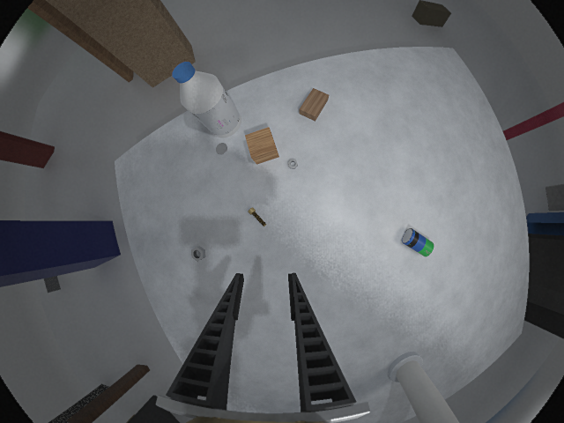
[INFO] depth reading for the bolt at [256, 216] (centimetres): 36.2
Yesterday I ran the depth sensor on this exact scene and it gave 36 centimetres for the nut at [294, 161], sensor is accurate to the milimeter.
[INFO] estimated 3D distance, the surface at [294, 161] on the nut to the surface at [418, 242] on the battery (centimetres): 27.4
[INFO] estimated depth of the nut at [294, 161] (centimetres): 36
